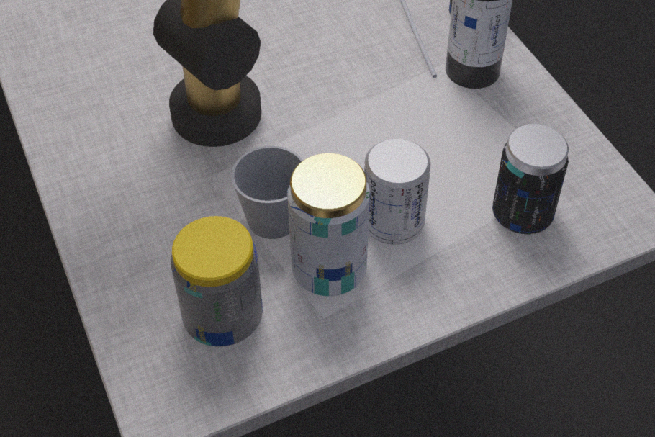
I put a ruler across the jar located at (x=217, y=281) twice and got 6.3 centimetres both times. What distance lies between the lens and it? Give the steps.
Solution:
Physical size ≈ 6.3 cm (your figure)
Opposite edges: (175, 289), (258, 273)
Apparent size = √((258 - 175)² + (289 - 273)²) = 85 px
Focal length ≈ 980 px
Depth = focal length · physical size / apparent size = 980 · 6.3 / 85 = 72.6 cm
